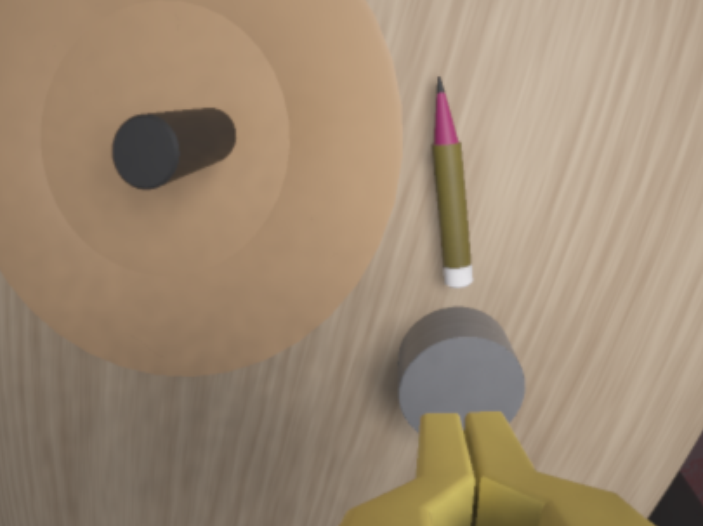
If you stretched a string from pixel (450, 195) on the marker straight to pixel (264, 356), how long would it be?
Approximately 105 mm.
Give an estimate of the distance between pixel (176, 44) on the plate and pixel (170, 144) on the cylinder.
Approximately 80 mm.
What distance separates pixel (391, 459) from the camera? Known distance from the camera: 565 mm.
565 mm.
